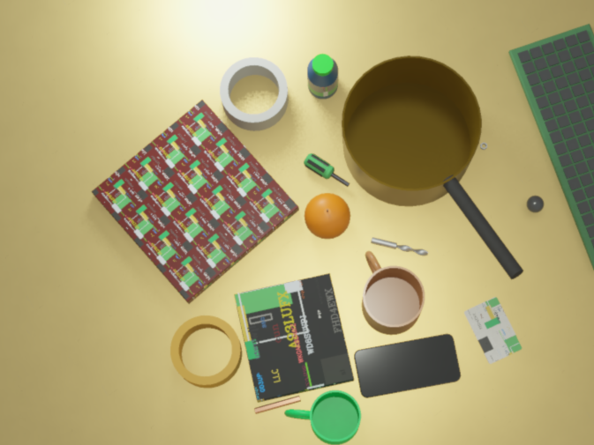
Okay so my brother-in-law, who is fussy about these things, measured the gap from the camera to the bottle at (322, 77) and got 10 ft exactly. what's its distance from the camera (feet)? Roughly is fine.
10
